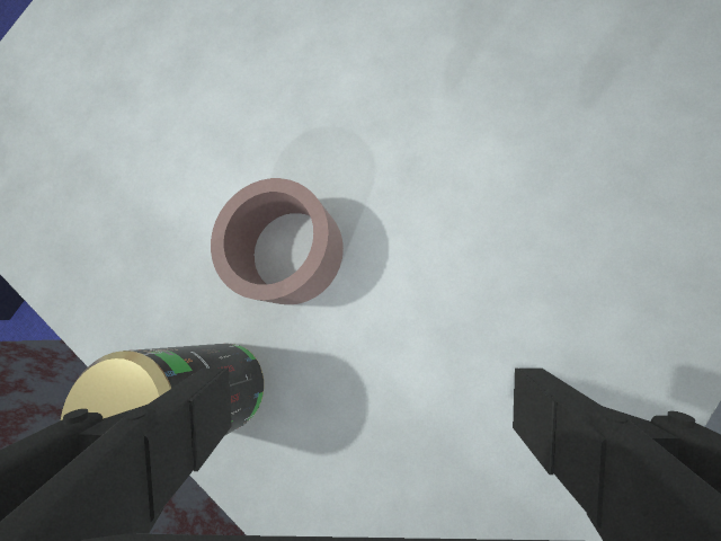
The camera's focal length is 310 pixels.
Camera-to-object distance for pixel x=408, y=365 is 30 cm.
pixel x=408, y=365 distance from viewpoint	30 cm
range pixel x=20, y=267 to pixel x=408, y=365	52.3 cm
